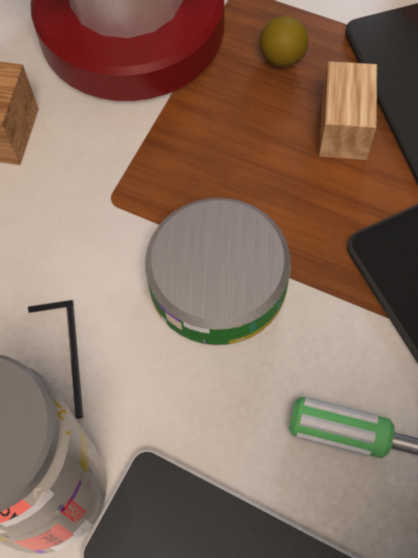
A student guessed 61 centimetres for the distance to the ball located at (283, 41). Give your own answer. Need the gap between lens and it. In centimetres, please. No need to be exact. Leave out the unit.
52

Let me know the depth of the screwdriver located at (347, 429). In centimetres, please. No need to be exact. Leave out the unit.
42

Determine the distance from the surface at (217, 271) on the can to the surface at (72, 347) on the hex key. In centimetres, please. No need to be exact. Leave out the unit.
10

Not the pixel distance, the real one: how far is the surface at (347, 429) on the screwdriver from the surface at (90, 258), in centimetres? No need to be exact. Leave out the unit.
19

